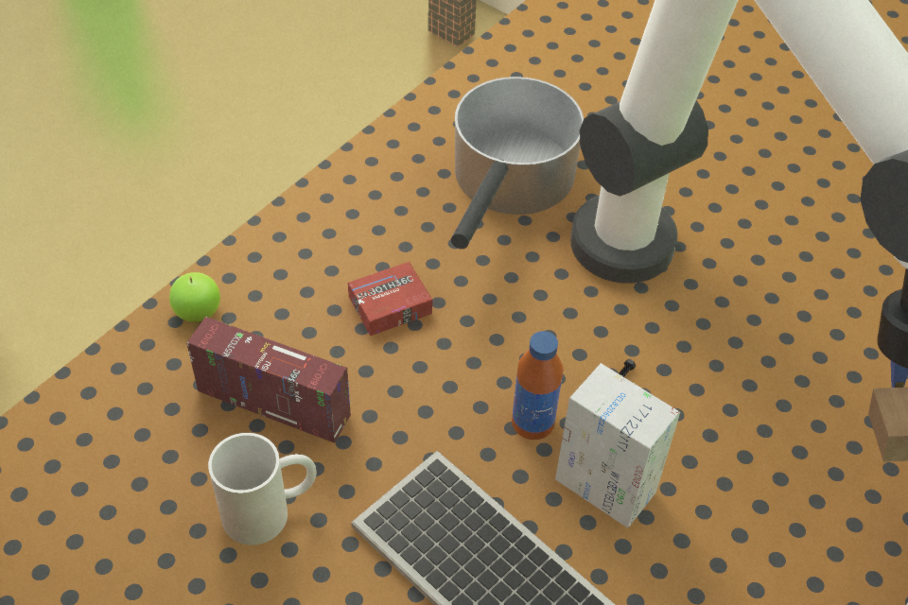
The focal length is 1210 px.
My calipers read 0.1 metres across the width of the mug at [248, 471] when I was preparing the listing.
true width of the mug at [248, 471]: 0.1 metres.
